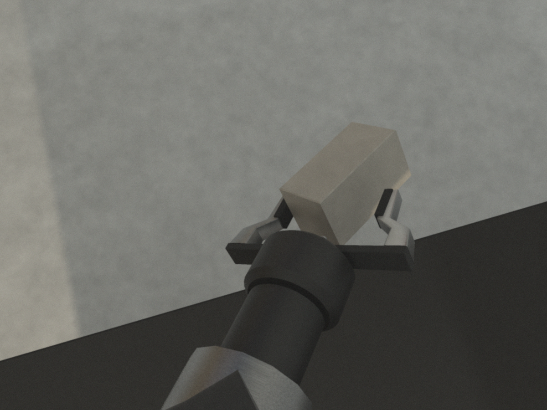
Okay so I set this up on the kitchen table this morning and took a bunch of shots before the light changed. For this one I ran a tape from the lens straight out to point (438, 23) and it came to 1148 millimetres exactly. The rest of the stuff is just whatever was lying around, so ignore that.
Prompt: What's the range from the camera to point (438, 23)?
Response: The depth is 1148 millimetres.

